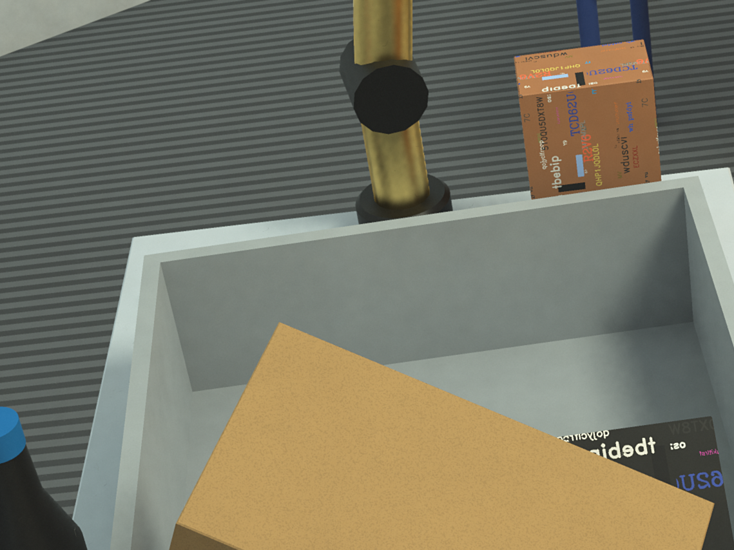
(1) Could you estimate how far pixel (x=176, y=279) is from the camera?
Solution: roughly 1.44 m
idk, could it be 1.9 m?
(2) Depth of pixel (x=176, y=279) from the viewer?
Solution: roughly 1.44 m
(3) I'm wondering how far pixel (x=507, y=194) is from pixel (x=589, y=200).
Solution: roughly 0.25 m
